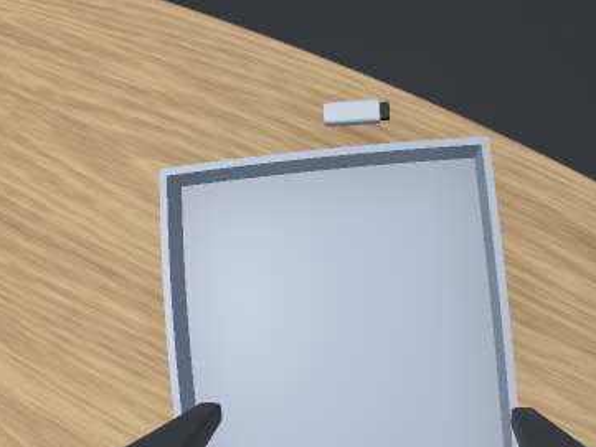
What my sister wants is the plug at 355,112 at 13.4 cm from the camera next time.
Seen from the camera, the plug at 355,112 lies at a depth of 39.4 cm.
